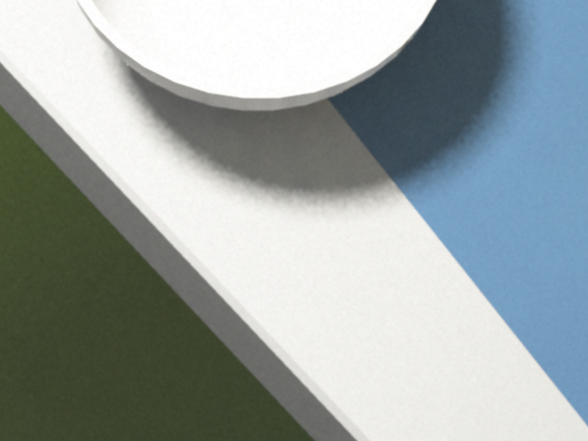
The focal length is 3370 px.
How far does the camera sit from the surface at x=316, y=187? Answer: 93.7 centimeters
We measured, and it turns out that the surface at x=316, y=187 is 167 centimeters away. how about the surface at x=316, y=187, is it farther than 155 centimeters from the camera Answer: Yep
